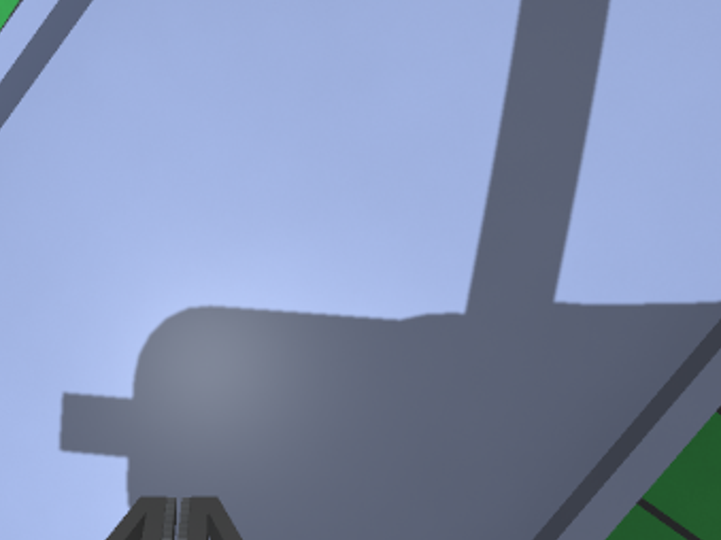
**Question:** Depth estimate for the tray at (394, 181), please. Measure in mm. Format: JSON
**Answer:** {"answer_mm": 216}

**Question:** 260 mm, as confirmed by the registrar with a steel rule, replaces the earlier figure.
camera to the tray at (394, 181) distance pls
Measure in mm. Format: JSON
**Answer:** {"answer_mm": 260}

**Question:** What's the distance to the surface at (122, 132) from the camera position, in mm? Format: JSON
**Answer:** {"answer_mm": 264}

